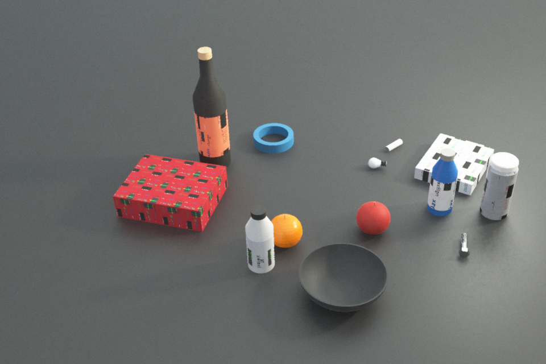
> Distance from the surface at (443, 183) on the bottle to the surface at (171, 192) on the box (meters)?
They're about 0.58 meters apart.
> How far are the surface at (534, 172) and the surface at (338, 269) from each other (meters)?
0.58 meters or so.
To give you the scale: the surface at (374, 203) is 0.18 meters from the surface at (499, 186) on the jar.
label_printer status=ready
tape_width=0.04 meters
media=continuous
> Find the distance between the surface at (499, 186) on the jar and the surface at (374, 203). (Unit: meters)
The stated value is 0.18 meters.
